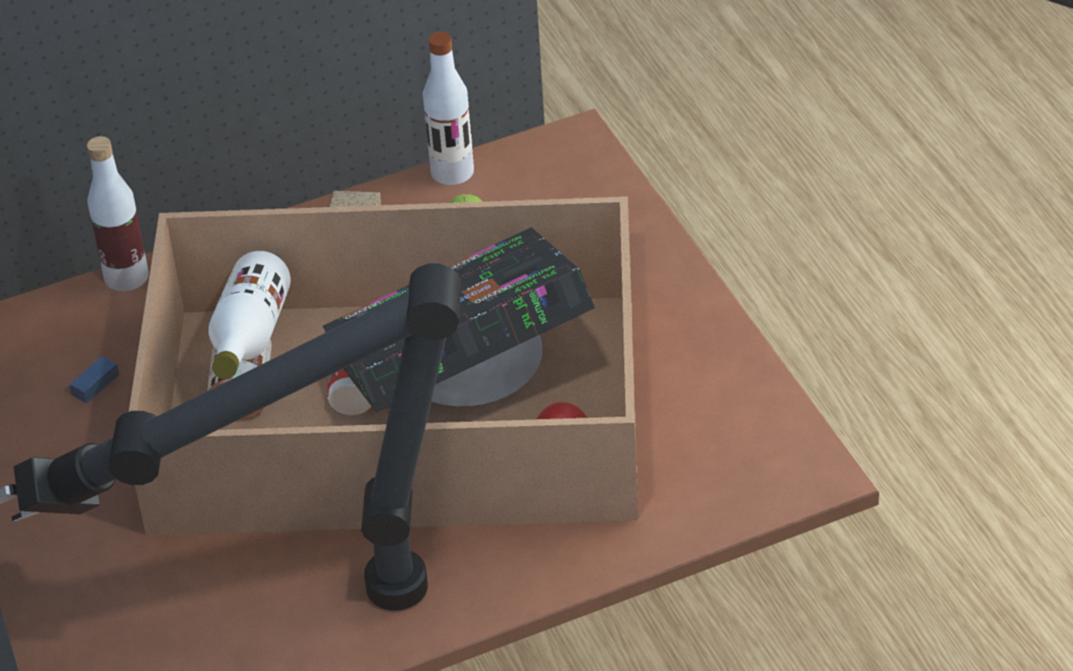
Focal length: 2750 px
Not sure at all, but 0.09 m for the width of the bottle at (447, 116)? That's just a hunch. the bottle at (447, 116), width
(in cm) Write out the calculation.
Distance ≈ 371.7 cm
Opposite edges: (424, 110), (467, 106)
Span in the image = √((467 - 424)² + (110 - 106)²) = 43 px
Physical span = distance × span in the image / focal length = 371.7 × 43 / 2750 = 5.8 cm
